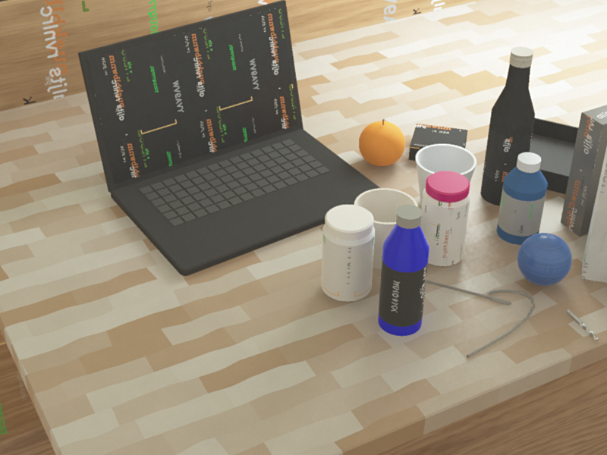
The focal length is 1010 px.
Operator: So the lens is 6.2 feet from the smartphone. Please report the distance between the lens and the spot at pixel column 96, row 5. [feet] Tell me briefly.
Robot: 5.4 feet or so.
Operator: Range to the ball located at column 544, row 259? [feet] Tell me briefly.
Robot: Close to 4.2 feet.
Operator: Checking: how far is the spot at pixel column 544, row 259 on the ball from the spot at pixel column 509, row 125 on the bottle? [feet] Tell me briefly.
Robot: My estimate is 0.7 feet.
